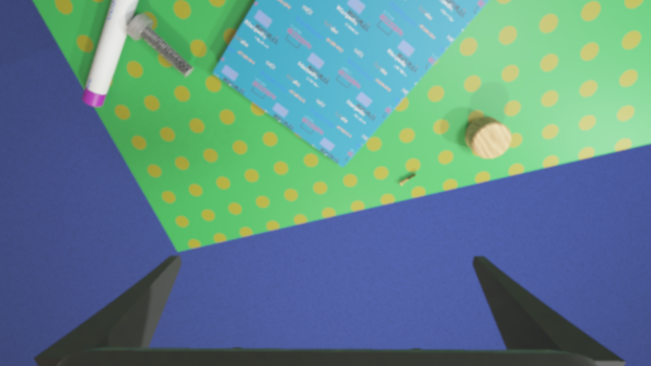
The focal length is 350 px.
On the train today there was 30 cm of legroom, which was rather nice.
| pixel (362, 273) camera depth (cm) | 134 |
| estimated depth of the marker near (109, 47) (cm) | 30 |
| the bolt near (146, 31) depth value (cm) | 30 |
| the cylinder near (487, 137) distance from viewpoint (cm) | 32 |
